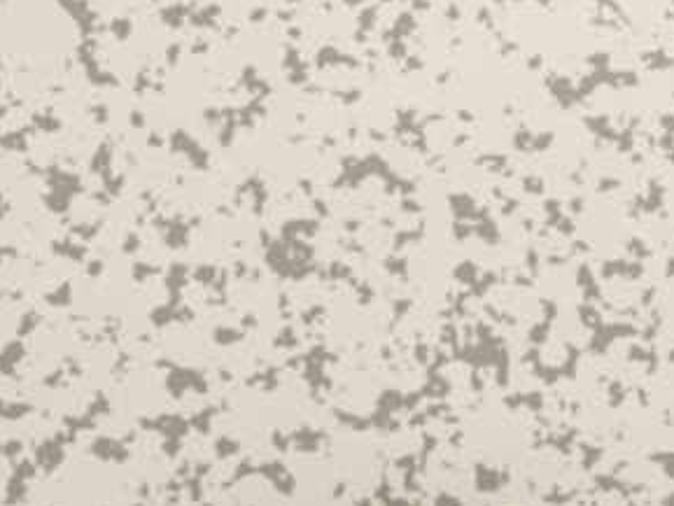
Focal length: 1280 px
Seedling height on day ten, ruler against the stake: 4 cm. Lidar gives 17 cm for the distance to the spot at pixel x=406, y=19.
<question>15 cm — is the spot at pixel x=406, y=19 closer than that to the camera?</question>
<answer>Nope</answer>
